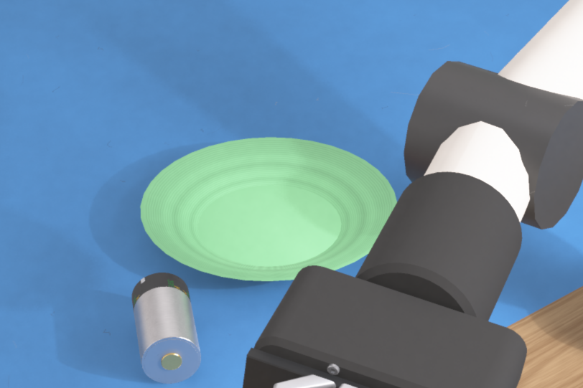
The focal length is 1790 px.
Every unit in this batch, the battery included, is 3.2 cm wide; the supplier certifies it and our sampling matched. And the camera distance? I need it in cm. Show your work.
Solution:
Real size ≈ 3.2 cm (your figure)
Endpoints: (137, 333), (194, 322)
Size in the image = √((194 − 137)² + (333 − 322)²) = 58 px
Distance = focal length × real size / size in the image = 1790 × 3.2 / 58 = 98.8 cm
